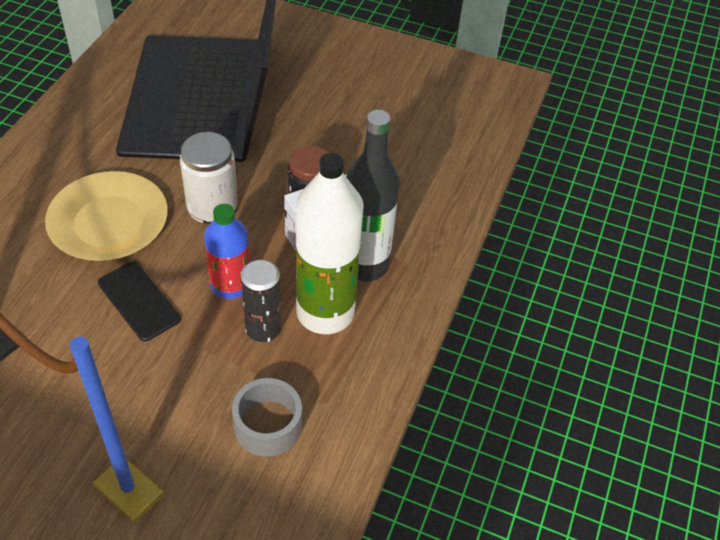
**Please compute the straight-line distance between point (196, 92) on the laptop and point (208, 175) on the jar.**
0.33 m

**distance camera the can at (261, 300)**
1.21 m

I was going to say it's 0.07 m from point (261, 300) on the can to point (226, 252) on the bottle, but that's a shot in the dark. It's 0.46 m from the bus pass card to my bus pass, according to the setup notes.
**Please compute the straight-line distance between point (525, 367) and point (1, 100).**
1.76 m

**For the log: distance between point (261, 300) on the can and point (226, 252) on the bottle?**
0.1 m

